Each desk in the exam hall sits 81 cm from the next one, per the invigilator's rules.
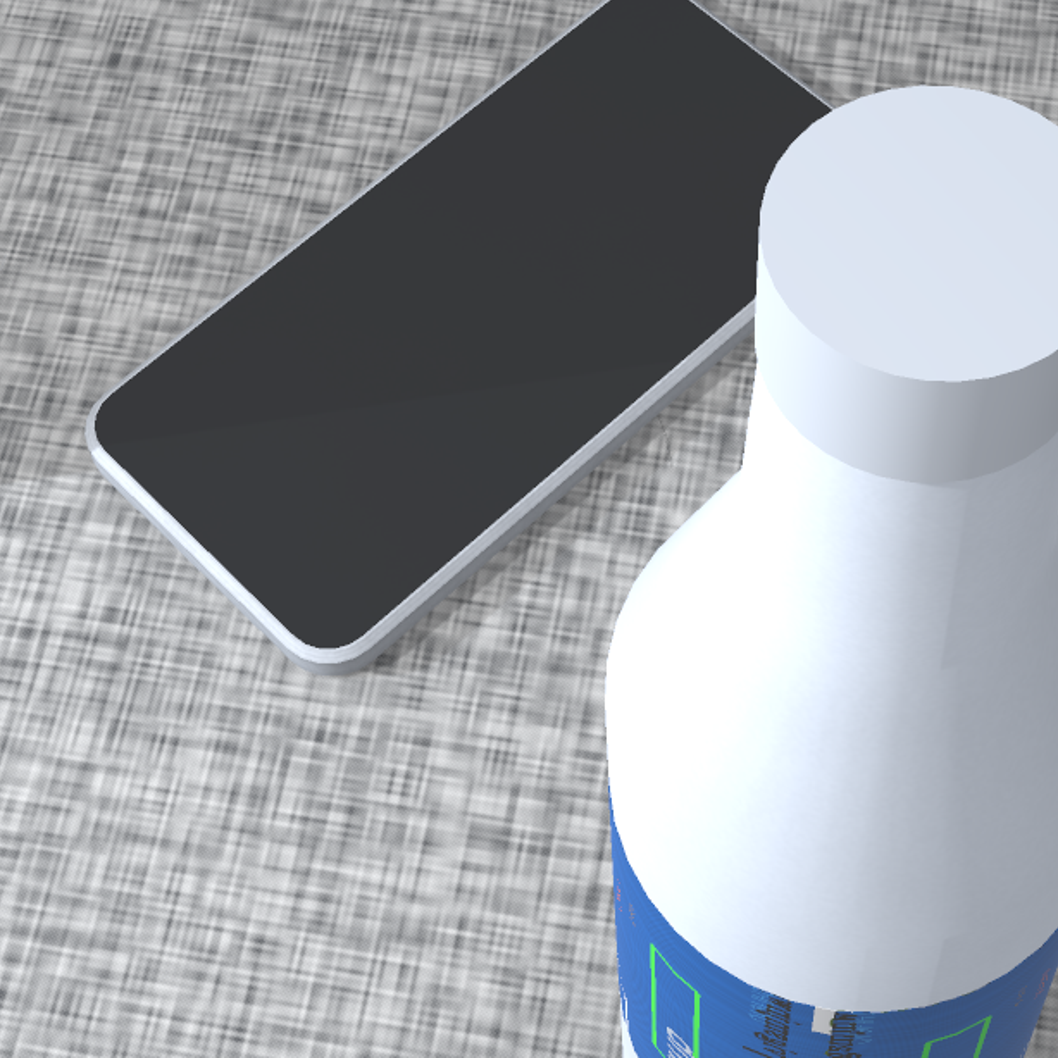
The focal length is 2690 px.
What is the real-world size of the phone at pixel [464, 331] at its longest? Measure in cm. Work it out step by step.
Distance: about 49.0 cm
Opposite edges: (195, 564), (776, 61)
Span in the image = sqrt((776 - 195)^2 + (564 - 61)^2) = 768 px
True span = distance * span in the image / focal length = 49.0 * 768 / 2690 = 14.0 cm
